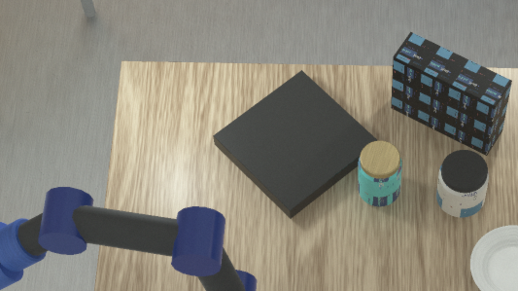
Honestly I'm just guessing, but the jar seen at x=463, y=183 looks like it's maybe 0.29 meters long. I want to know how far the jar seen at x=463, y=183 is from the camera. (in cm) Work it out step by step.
Physical span ≈ 11.7 cm
Edge pixels: (459, 216), (466, 150)
Span in pixels = √((466 - 459)² + (216 - 150)²) = 66 px
Focal length ≈ 1270 px
Depth = focal length × physical span / span in pixels = 1270 × 11.7 / 66 = 225.1 cm
